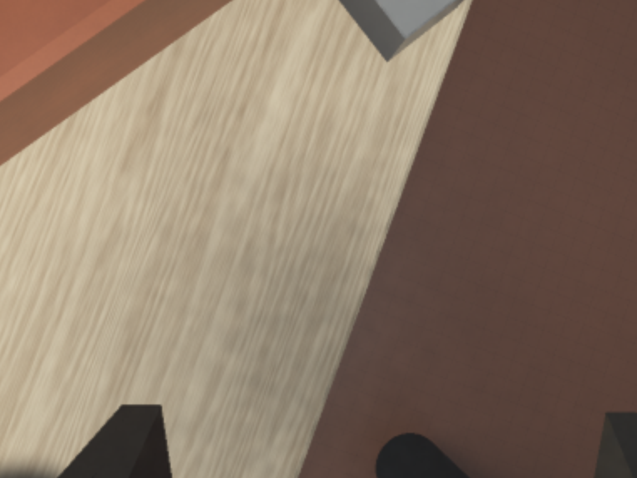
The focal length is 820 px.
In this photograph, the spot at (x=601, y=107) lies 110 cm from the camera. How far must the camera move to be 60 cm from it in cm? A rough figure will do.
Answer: 50 cm
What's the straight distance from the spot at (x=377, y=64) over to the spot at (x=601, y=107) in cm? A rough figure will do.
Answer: Around 84 cm
